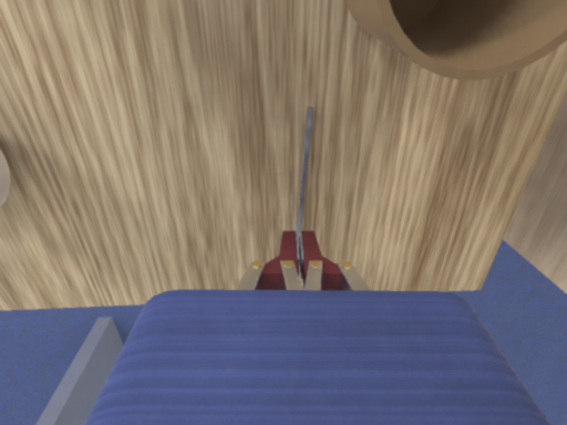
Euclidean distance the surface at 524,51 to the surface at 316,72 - 9 centimeters
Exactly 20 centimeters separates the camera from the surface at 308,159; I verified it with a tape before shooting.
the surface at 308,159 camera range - 20 centimeters
